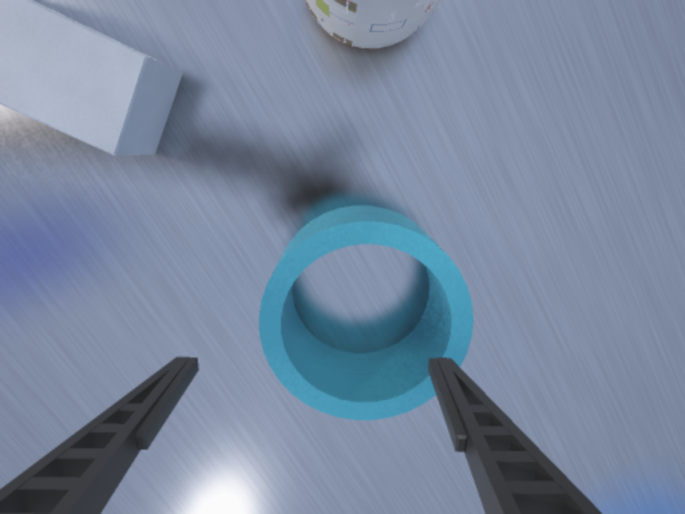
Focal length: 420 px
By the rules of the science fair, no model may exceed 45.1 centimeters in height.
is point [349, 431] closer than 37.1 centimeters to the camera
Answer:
yep
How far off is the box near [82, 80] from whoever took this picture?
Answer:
16.8 centimeters
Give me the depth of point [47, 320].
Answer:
23.8 centimeters
